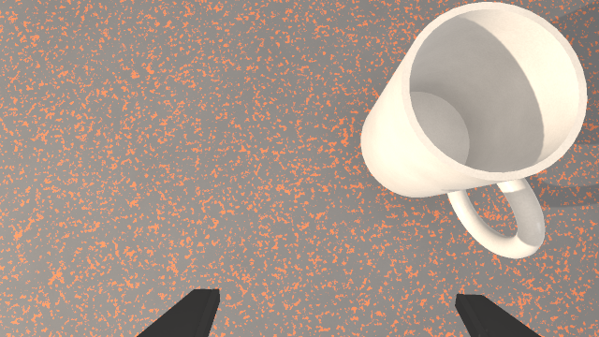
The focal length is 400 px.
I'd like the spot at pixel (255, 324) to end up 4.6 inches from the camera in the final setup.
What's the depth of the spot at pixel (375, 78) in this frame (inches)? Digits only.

10.1

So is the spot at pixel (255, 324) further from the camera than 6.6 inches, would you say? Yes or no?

Yes

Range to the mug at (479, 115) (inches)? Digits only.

9

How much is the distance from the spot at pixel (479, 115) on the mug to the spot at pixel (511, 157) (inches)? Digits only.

2

